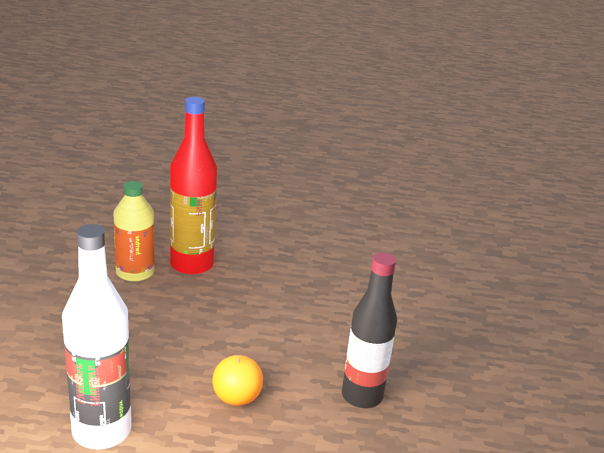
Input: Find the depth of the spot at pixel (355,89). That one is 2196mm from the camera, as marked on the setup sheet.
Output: The depth is 2196mm.
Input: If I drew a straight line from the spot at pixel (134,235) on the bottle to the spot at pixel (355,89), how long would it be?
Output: I get 1065mm.
